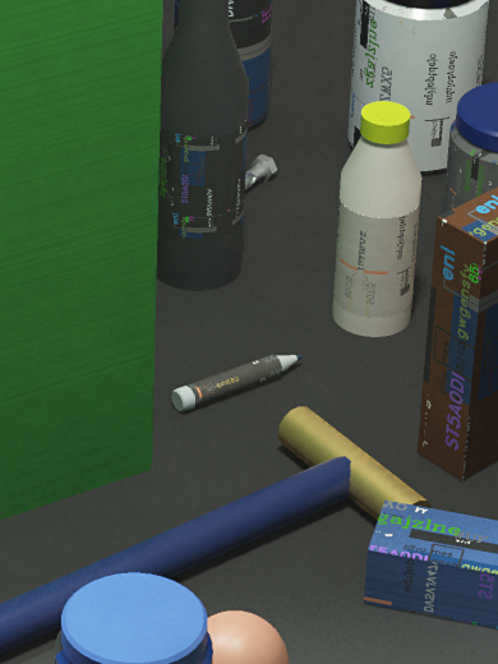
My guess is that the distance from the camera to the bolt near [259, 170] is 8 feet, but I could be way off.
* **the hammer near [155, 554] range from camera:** 5 feet
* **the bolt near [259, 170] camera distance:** 6 feet
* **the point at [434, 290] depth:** 5 feet
